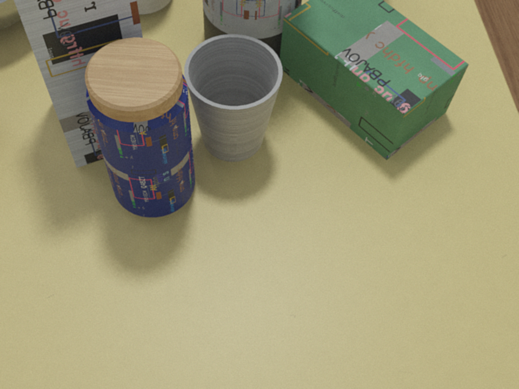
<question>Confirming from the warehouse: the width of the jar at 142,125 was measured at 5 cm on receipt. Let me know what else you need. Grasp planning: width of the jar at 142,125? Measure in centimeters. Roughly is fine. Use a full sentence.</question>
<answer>The true width of the jar at 142,125 is 5 cm.</answer>
